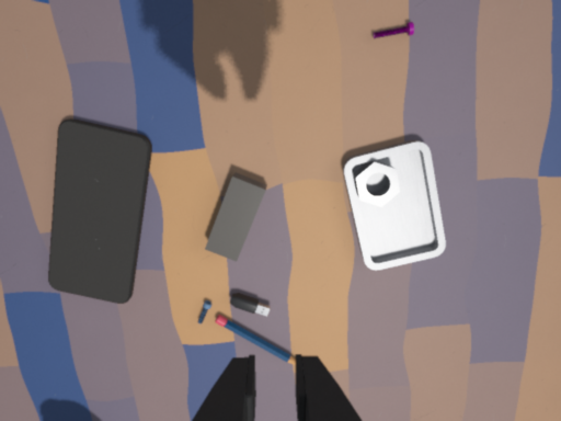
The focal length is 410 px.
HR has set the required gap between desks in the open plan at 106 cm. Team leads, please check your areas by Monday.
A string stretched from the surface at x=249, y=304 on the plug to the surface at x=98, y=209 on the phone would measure 16 cm.
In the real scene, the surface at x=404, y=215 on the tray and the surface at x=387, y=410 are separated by 21 cm, point to point.
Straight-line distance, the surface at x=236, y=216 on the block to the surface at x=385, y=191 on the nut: 12 cm.
